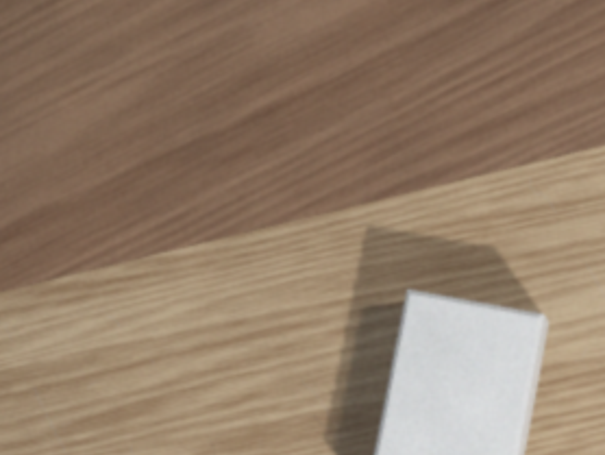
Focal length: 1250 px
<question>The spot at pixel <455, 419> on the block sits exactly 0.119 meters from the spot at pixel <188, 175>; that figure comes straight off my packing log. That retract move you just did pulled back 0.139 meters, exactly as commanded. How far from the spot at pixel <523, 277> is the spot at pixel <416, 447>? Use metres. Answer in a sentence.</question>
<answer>I get 0.062 meters.</answer>
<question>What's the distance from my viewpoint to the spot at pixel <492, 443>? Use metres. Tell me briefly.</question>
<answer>0.33 meters from the camera.</answer>
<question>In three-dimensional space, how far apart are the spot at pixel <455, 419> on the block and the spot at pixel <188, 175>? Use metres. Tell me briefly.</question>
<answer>0.119 meters</answer>
